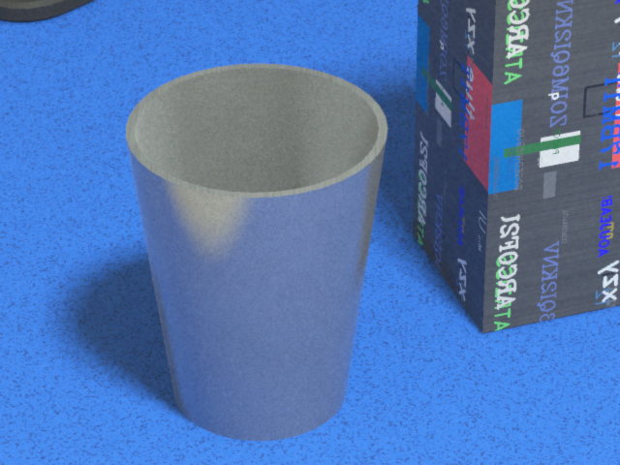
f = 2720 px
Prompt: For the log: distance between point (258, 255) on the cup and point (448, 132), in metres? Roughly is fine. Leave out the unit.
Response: 0.13

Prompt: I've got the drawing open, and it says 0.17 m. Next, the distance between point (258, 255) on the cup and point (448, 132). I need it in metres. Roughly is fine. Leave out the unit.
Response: 0.17

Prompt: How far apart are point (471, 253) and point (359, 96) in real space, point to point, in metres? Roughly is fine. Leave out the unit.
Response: 0.12

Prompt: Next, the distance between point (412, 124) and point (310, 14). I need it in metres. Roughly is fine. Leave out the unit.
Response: 0.14

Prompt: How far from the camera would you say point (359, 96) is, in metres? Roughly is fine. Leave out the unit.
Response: 1.21

